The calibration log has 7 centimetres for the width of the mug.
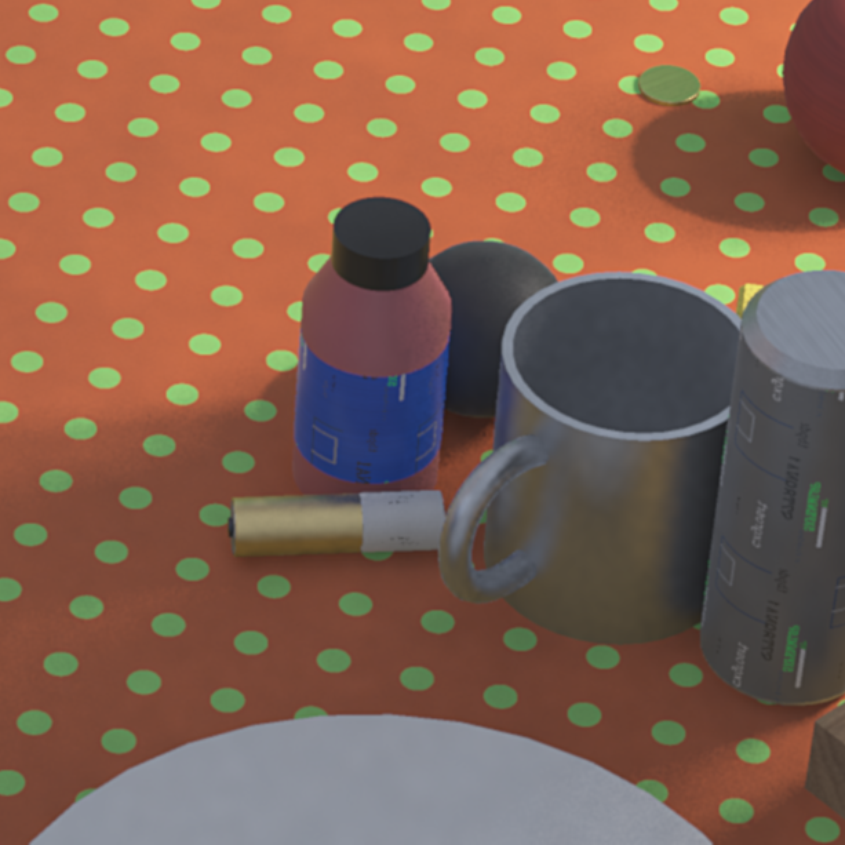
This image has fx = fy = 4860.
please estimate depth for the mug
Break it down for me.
True span = 7.0 cm (as stated)
Edges: (494, 441), (720, 471)
Span in the image = sqrt((720 - 494)^2 + (471 - 441)^2) = 228 px
Depth = focal length * true span / span in the image = 4860 * 7.0 / 228 = 149.2 cm
